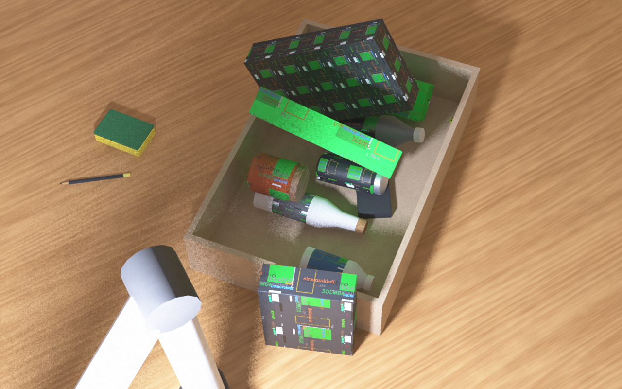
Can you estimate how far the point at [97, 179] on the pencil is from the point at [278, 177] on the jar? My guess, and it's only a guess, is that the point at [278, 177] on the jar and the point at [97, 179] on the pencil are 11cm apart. 42cm.
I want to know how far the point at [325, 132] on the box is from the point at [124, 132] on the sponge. 54cm.
